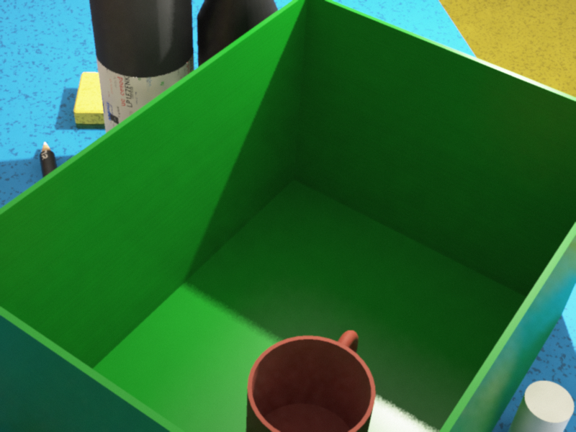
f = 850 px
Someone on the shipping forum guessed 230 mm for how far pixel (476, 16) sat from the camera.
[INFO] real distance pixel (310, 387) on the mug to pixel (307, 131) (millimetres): 270
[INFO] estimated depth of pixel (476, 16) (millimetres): 2924
